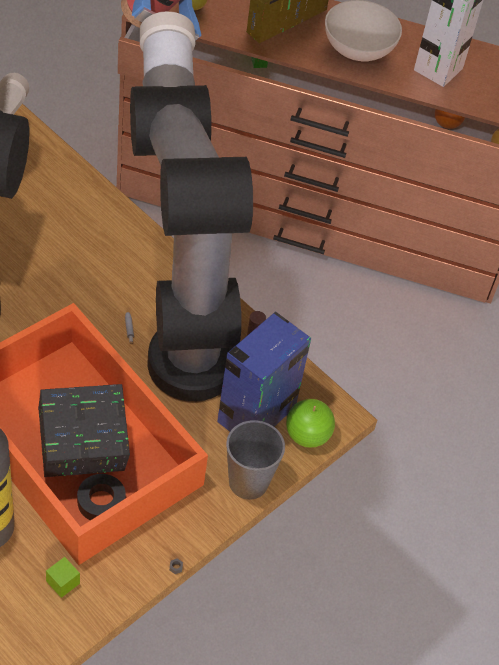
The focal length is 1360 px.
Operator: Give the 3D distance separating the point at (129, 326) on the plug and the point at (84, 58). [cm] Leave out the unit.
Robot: 158
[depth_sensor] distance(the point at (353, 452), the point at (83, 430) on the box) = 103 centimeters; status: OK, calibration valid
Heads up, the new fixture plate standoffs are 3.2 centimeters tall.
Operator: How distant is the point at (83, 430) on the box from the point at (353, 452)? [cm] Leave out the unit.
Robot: 103
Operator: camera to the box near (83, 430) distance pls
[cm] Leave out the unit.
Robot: 158
